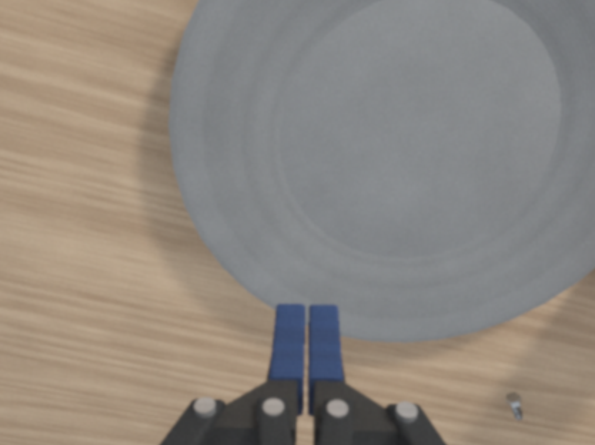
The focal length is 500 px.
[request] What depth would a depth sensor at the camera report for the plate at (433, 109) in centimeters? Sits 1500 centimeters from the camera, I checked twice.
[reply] About 24.8 centimeters, going by the photo. Is 1500 centimeters a typo?
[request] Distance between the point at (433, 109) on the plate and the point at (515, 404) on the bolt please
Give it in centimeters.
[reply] 22.7 centimeters
